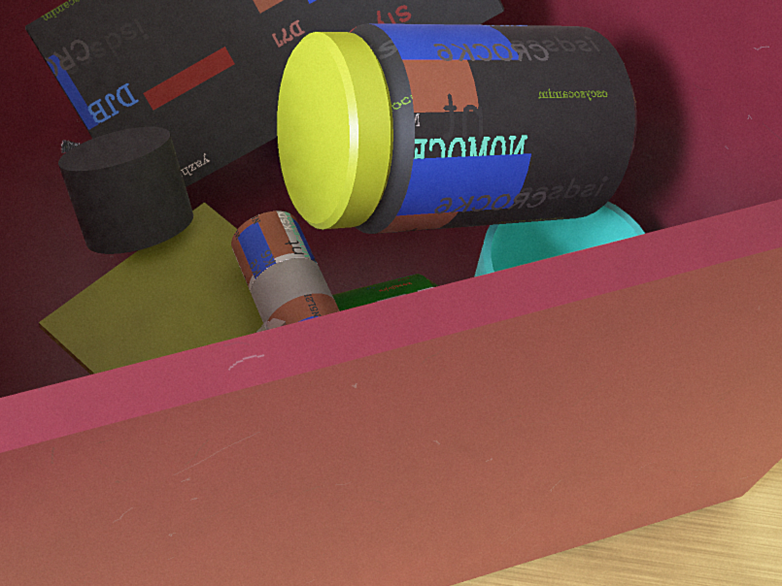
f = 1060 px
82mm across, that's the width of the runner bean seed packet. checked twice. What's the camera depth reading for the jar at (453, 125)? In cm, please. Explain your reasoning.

Actual size ≈ 6.7 cm
Endpoints: (457, 24), (457, 227)
Size in the image = 227 - 24 = 203 px
Depth = focal length · actual size / size in the image = 1060 · 6.7 / 203 = 35.0 cm
